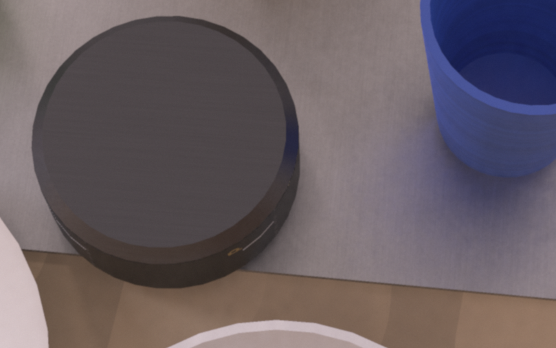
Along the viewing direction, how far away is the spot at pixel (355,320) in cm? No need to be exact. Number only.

55

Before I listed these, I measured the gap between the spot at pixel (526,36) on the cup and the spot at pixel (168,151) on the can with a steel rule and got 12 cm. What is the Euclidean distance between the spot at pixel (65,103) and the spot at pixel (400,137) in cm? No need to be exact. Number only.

11

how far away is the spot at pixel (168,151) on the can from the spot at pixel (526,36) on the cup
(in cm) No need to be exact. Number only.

12

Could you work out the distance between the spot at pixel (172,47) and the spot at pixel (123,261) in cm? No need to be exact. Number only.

7

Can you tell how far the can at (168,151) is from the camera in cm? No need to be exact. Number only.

49

